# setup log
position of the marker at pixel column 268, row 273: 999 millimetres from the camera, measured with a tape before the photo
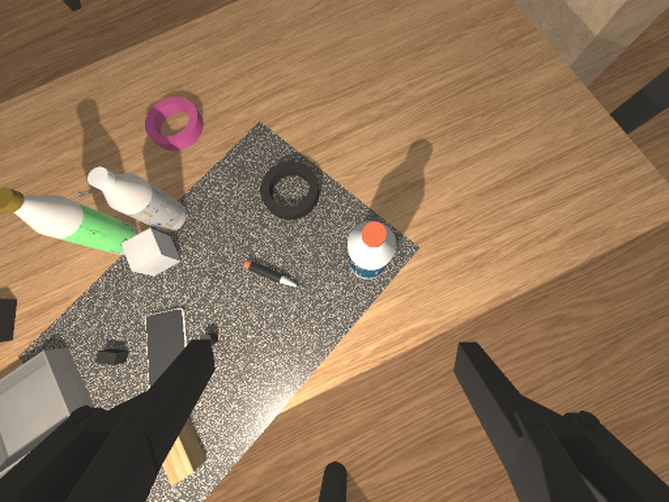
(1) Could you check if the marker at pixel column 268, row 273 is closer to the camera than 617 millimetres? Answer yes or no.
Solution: no
